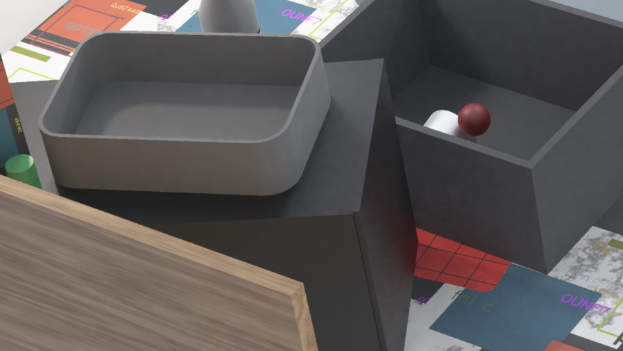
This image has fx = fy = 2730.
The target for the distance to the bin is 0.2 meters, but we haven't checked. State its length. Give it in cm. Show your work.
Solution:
Distance from the camera ≈ 320.0 cm
Edges: (43, 109), (325, 115)
Size in pixels = √((325 − 43)² + (115 − 109)²) = 282 px
True size = distance from the camera × size in pixels ÷ focal length = 320.0 × 282 ÷ 2730 = 33.1 cm
